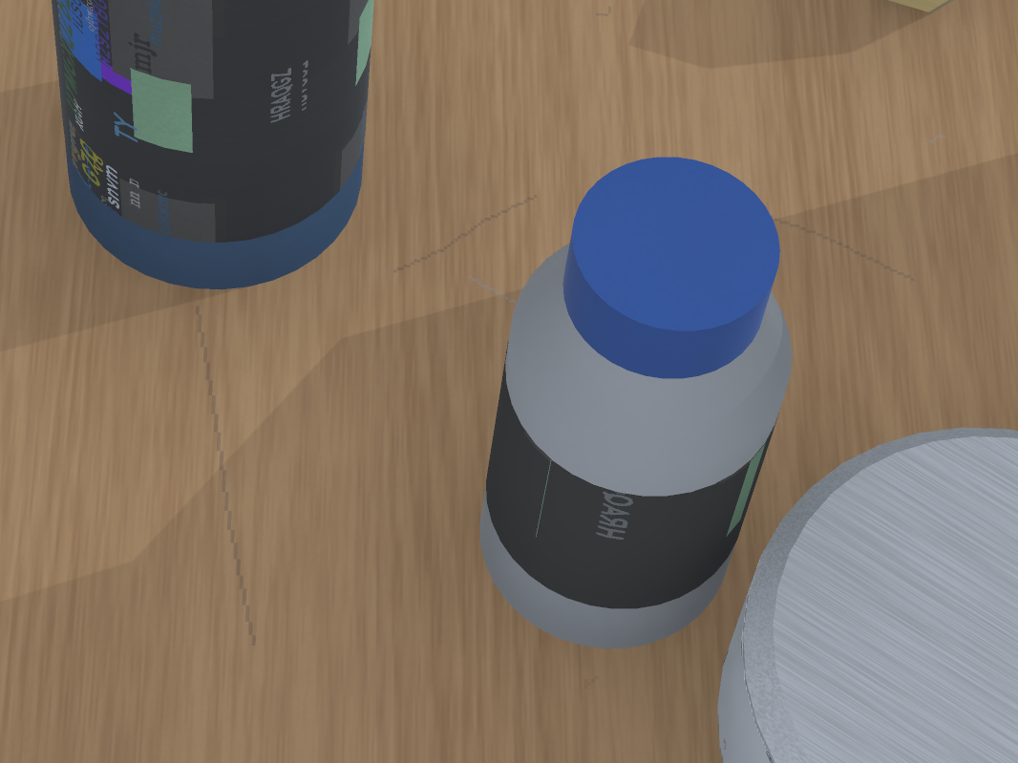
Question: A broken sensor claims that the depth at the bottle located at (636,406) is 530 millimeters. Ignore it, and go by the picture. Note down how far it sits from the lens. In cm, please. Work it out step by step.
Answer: Real size ~ 4.2 cm
Edge pixels: (505, 361), (769, 442)
Size in pixels = sqrt((769 - 505)**2 + (442 - 361)**2) = 276 px
Focal length ~ 2740 px
Distance from the camera = focal length * real size / size in pixels = 2740 * 4.2 / 276 = 41.7 cm
